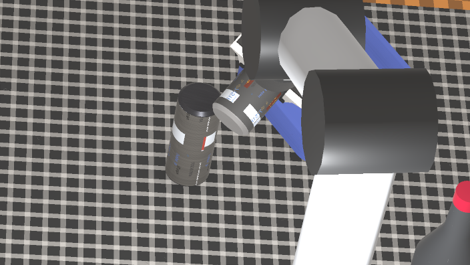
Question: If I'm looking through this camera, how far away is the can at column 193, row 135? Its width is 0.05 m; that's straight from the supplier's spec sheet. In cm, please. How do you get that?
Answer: Physical size = 5.0 cm (from the question)
Opposite edges: (171, 130), (216, 138)
Apparent size = sqrt((216 - 171)^2 + (138 - 130)^2) = 46 px
Focal length ≈ 2700 px
Distance from the camera = focal length * physical size / apparent size = 2700 * 5.0 / 46 = 293.5 cm
